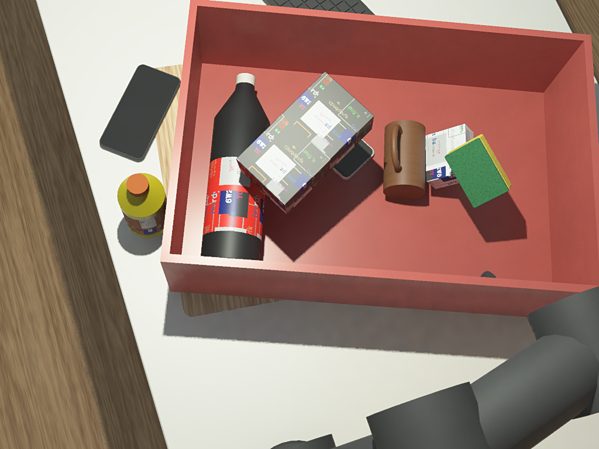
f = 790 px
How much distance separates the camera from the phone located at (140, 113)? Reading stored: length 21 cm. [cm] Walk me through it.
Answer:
Actual size = 21.0 cm (your figure)
Endpoints: (119, 154), (160, 71)
Size in the image = √((160 - 119)² + (154 - 71)²) = 93 px
Distance from the camera = focal length × actual size / size in the image = 790 × 21.0 / 93 = 178.4 cm
